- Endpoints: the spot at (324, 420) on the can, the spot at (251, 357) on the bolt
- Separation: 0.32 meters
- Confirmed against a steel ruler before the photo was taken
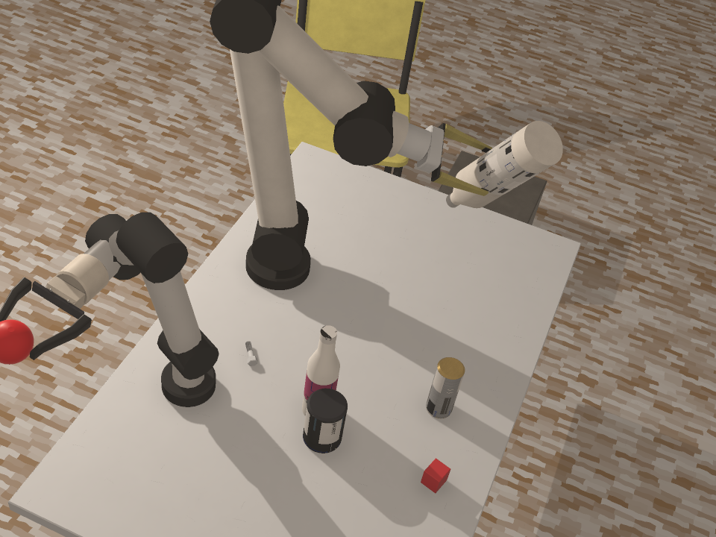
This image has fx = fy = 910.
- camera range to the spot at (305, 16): 3.74 meters
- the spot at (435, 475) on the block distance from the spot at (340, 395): 0.27 meters
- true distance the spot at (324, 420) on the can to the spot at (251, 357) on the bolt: 0.32 meters
